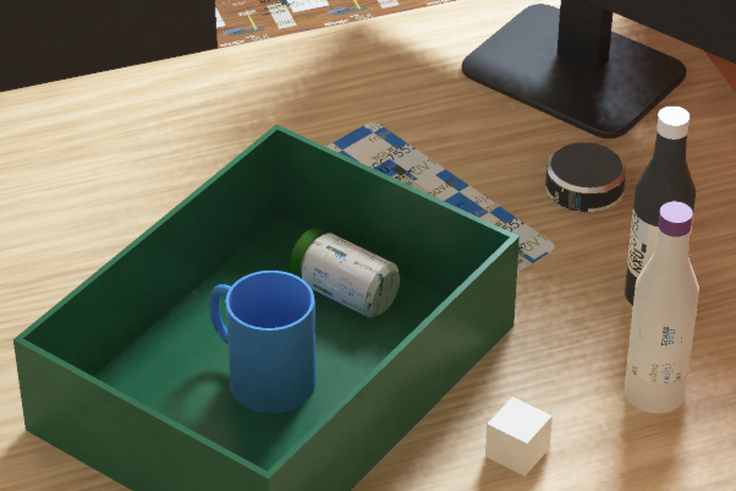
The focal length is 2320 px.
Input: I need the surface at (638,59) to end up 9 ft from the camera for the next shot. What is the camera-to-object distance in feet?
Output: 8.7 ft.
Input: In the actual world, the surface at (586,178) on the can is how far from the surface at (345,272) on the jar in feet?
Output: 1 ft.
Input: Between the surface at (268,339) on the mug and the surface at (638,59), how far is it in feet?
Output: 2.3 ft.
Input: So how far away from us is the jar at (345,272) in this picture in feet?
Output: 7.6 ft.
